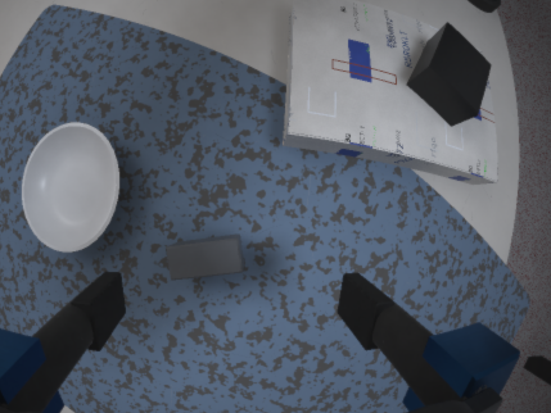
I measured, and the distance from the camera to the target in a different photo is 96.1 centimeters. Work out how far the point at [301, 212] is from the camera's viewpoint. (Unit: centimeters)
It's roughly 20.2 cm from the lens.
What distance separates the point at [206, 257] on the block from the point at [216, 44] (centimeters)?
~17.3 cm
